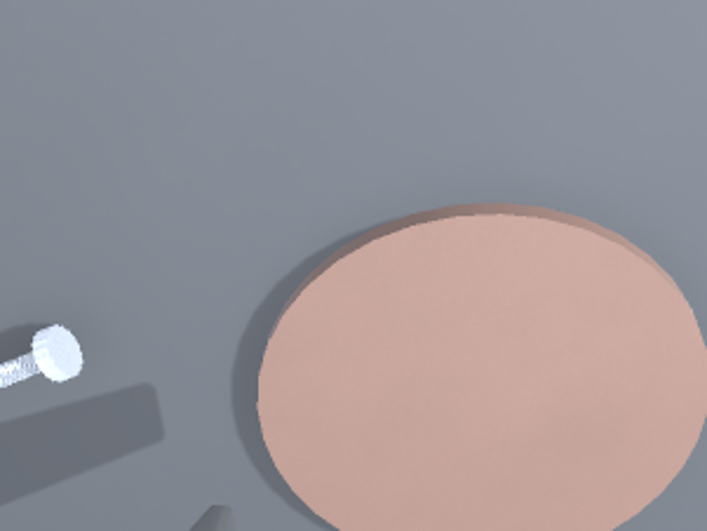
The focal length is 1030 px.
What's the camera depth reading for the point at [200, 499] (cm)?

Approx. 21.3cm

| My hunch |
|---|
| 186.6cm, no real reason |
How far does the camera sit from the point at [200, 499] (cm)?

Approx. 21.3cm

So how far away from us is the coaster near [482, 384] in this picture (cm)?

Approx. 18.9cm

